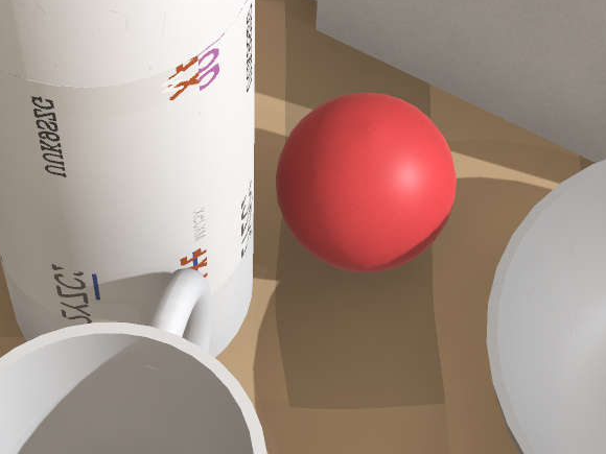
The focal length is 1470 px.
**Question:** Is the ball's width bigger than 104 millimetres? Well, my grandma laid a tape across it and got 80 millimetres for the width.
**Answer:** No

